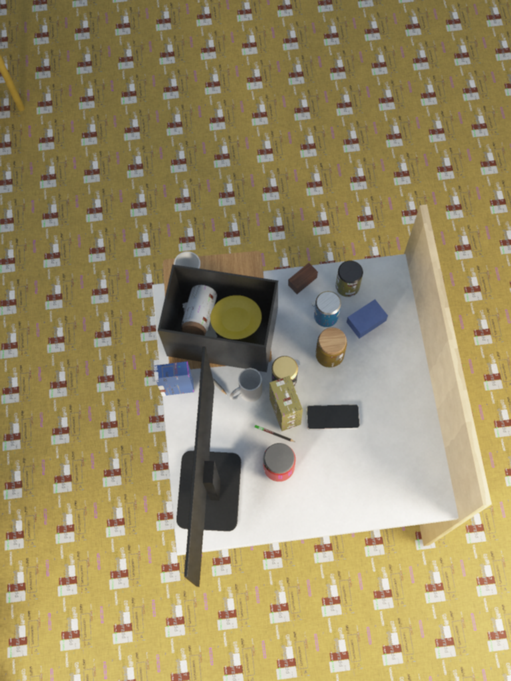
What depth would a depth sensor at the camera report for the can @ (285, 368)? 242cm
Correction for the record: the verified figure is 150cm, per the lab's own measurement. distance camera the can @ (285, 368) 150cm
